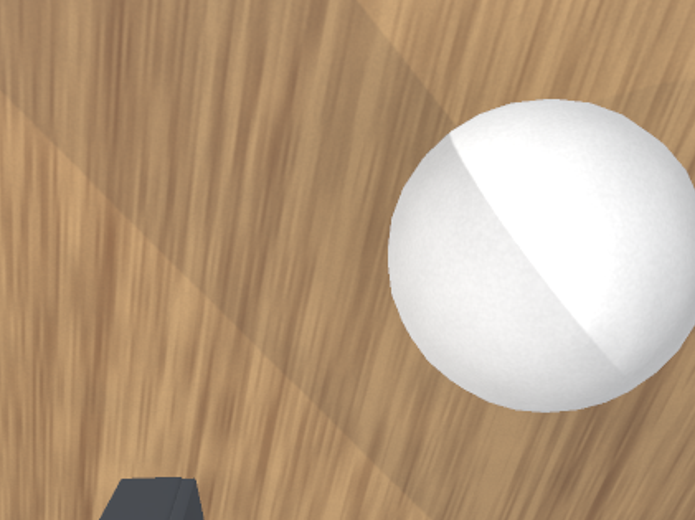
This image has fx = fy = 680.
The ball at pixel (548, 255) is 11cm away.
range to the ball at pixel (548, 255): 11cm.
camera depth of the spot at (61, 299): 19cm.
